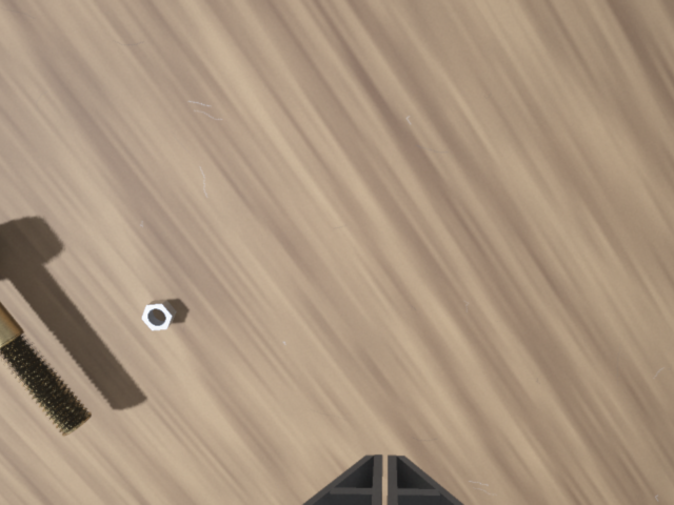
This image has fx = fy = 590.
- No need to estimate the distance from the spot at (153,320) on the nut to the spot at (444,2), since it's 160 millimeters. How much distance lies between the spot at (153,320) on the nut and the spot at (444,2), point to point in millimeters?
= 160
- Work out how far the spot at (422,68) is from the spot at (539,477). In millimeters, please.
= 172
